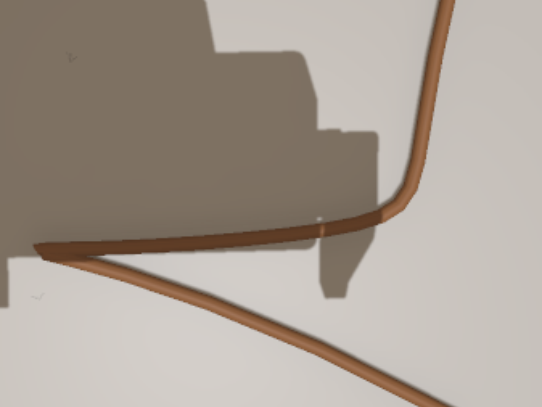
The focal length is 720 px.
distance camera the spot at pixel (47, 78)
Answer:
19.5 centimetres.
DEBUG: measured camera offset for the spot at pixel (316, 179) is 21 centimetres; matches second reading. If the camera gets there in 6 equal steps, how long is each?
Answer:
3.5 centimetres.
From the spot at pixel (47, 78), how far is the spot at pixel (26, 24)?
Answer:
1.6 centimetres.
